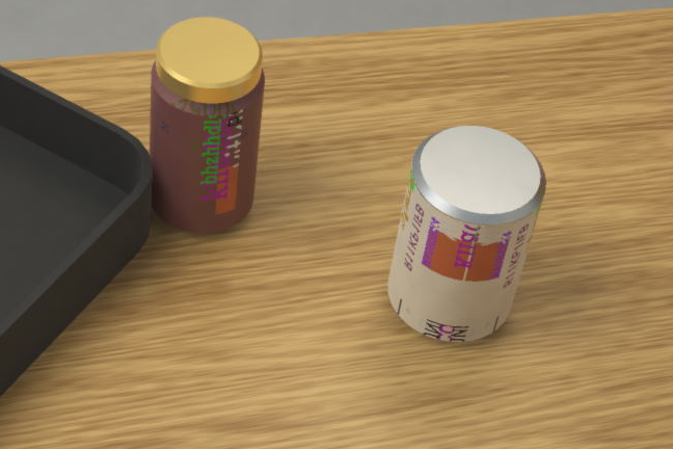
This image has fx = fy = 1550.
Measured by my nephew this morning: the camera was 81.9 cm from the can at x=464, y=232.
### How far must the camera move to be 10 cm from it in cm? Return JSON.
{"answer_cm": 71.9}

